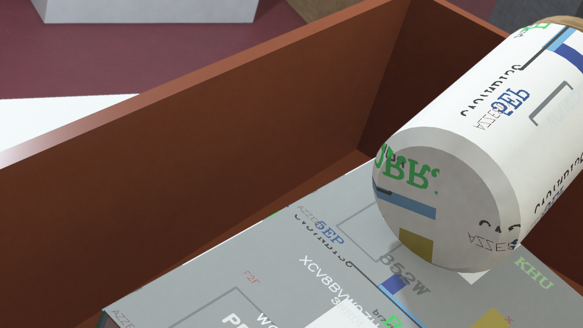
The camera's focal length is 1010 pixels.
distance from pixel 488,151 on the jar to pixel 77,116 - 11.7 inches
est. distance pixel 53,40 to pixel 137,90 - 9.3 inches
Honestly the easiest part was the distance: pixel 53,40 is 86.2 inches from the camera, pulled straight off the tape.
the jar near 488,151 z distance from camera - 15.9 inches
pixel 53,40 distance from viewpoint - 86.2 inches
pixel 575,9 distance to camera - 82.7 inches
